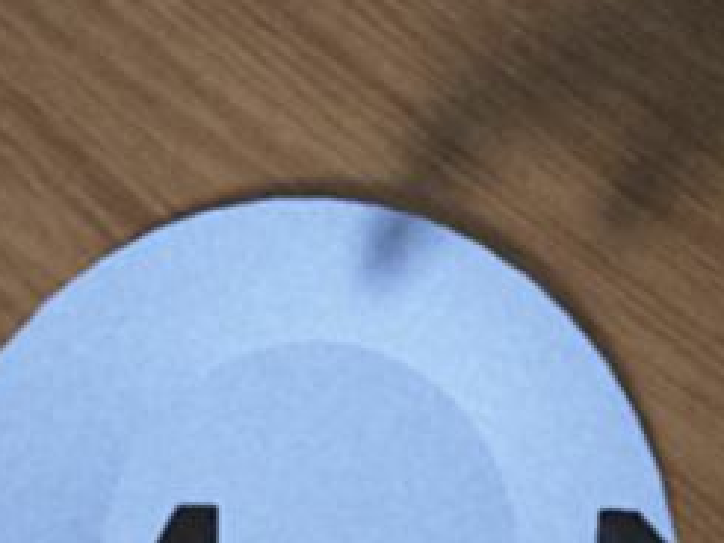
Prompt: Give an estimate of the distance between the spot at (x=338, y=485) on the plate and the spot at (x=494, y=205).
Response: My estimate is 12.2 centimeters.

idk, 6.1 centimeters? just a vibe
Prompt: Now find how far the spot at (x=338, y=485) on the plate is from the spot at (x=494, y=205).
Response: Roughly 12.2 centimeters.

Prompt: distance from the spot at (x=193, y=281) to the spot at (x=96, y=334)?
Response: roughly 3.4 centimeters

